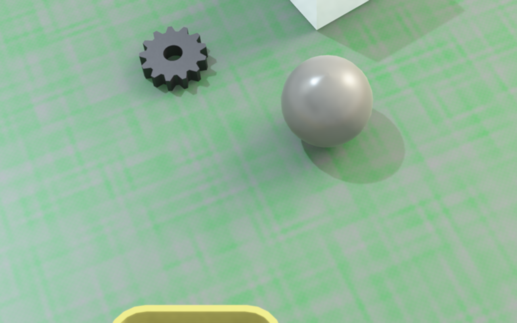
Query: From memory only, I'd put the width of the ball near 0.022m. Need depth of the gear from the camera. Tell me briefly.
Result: The gear has a depth from the camera of 0.494m.
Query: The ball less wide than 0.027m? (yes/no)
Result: no
